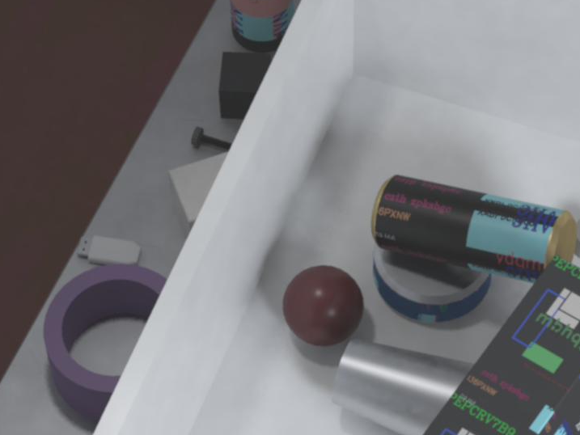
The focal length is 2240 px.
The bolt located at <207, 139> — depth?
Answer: 1.66 metres
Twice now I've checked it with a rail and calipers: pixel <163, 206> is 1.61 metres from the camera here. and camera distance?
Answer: 1.61 metres
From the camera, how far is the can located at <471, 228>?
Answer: 1.48 metres
